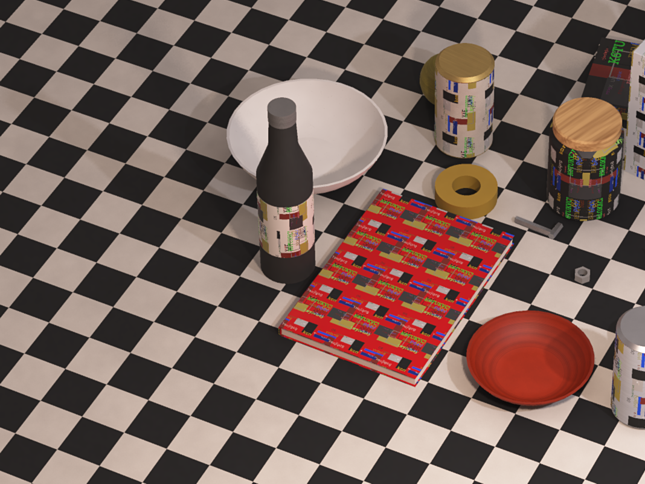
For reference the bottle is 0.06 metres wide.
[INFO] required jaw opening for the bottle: 0.06 metres
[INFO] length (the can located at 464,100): 0.13 metres
